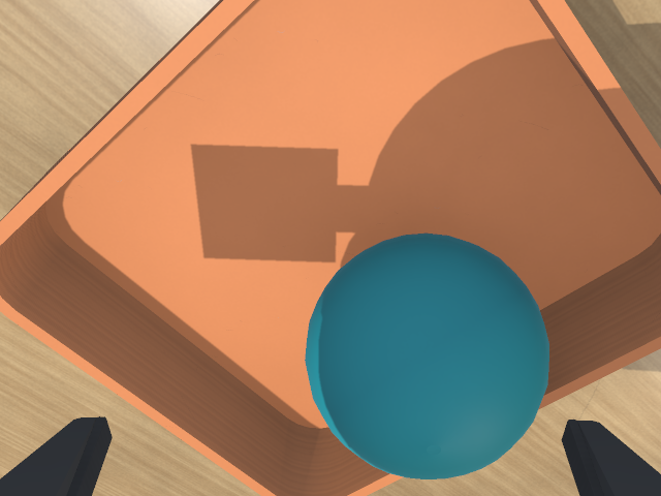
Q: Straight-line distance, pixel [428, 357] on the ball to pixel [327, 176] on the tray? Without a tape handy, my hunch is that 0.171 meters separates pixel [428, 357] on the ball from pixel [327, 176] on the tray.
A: About 0.056 meters
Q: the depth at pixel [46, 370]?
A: About 0.207 meters
